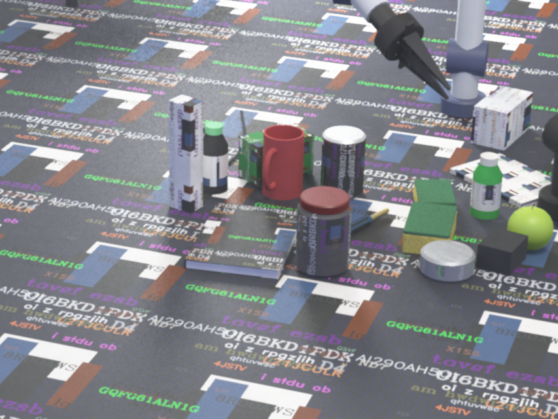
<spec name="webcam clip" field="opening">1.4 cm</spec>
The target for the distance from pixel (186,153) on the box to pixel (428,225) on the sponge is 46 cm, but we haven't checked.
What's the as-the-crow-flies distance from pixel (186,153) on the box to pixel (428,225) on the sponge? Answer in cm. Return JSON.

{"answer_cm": 41}

